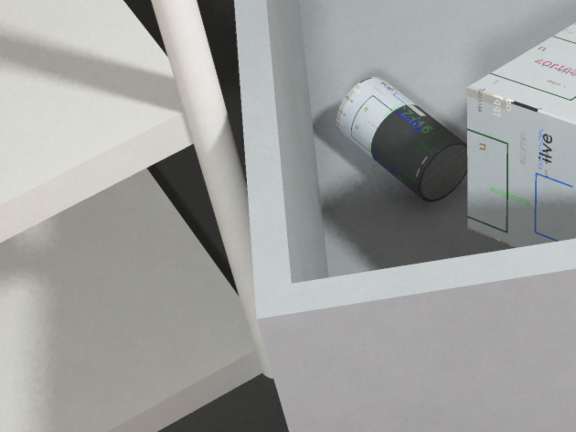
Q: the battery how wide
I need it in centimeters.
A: 3.2
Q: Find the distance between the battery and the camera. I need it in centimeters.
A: 80.5
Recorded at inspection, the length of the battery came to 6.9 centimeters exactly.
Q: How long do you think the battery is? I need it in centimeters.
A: 6.9
